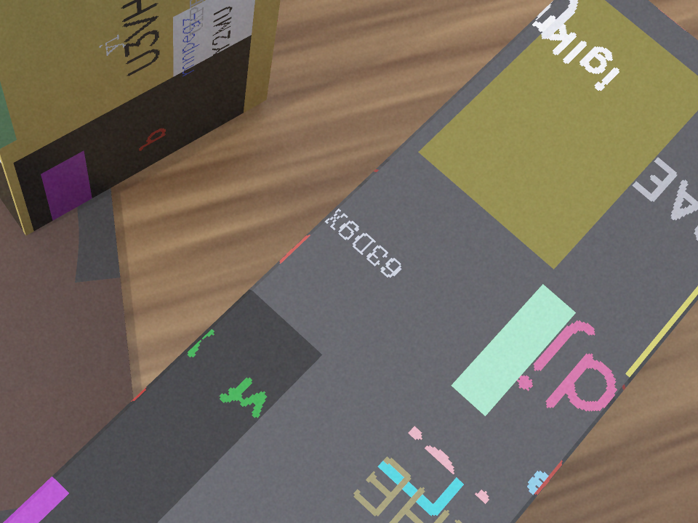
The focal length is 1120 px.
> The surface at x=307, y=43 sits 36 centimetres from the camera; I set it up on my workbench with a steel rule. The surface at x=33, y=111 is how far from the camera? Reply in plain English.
The camera sees the surface at x=33, y=111 at a depth of 26.7 centimetres.
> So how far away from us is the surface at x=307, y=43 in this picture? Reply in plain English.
Seen from the camera, the surface at x=307, y=43 lies at a depth of 36 centimetres.
